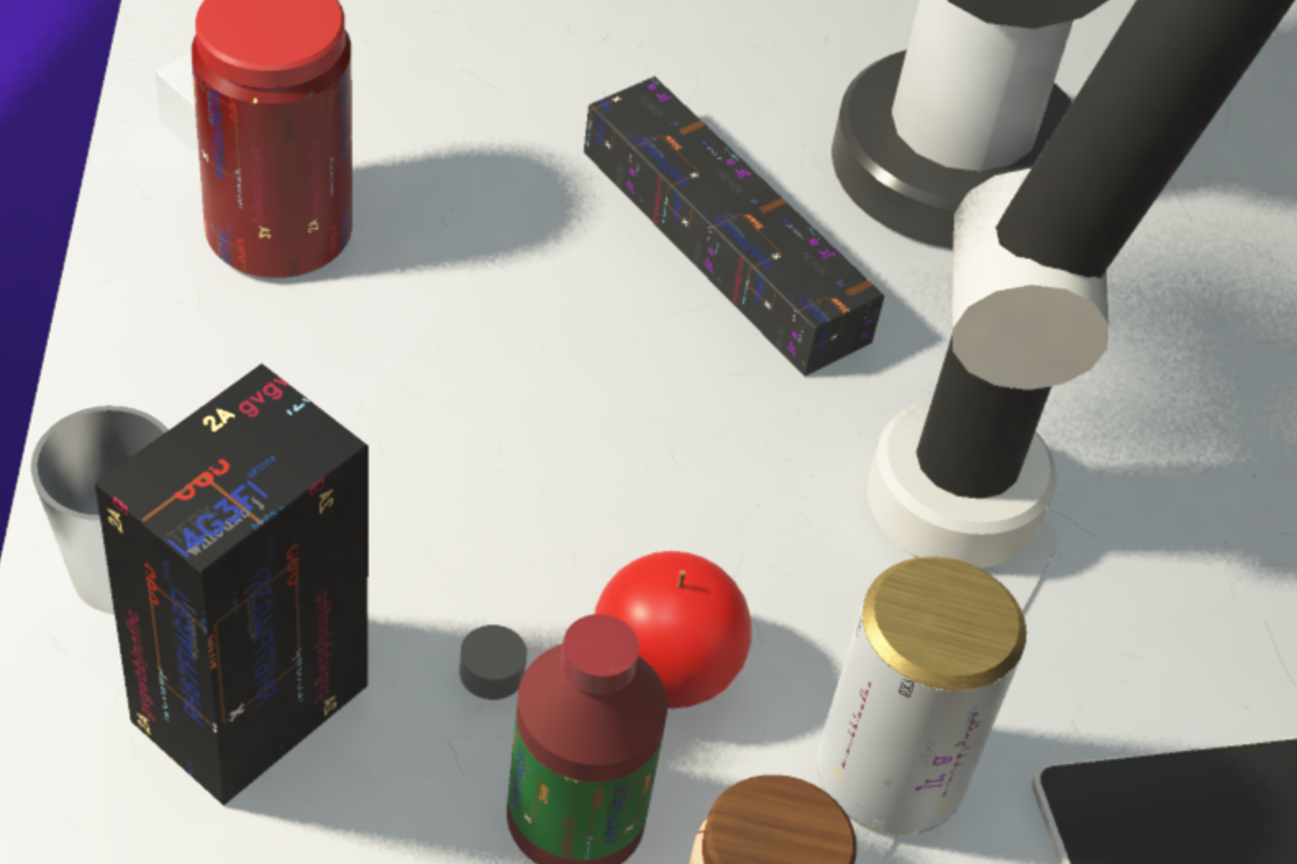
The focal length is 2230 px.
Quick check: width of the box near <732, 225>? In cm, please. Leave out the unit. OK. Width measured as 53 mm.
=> 5.3
